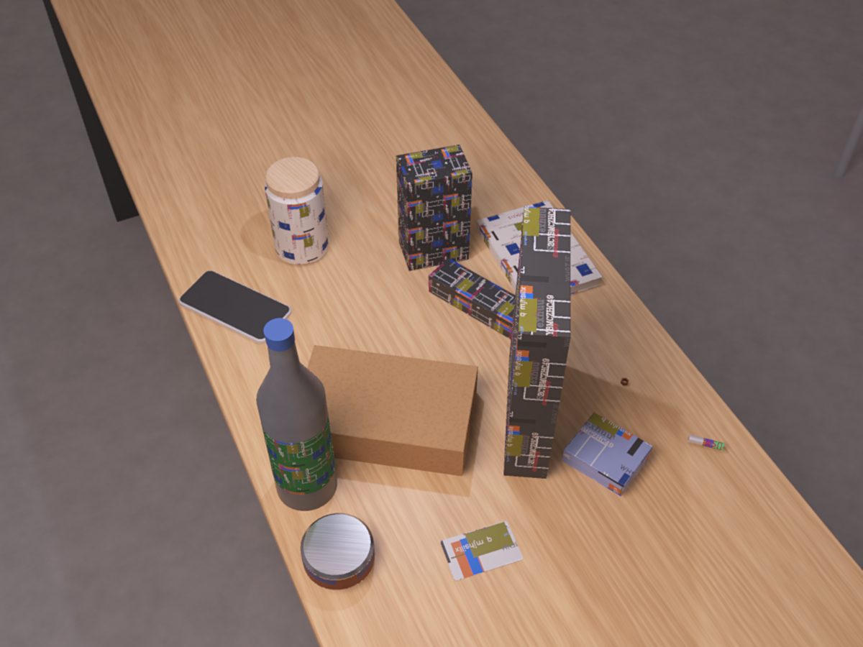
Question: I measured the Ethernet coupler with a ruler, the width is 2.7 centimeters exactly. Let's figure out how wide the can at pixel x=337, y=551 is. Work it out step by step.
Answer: Distance from the camera ≈ 113.3 cm
Opposite edges: (300, 551), (374, 551)
Apparent span = 374 - 300 = 74 px
Focal length ≈ 990 px
Actual span = distance from the camera · apparent span / focal length = 113.3 · 74 / 990 = 8.5 cm
